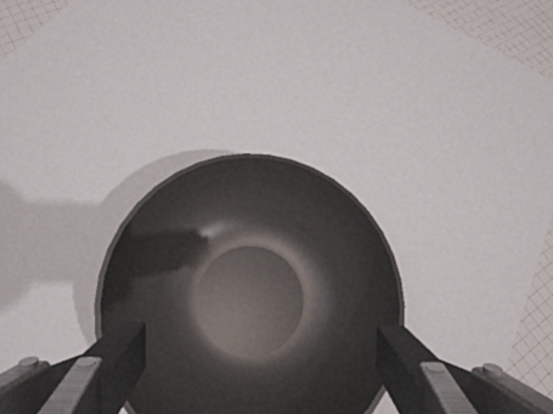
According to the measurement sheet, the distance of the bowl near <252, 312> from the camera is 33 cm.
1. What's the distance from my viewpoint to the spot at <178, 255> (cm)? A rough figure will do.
About 33 cm
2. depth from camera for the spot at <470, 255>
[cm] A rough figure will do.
About 38 cm
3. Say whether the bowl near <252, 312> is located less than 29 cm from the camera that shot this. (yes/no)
No
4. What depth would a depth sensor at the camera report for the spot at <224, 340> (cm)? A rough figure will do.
About 32 cm
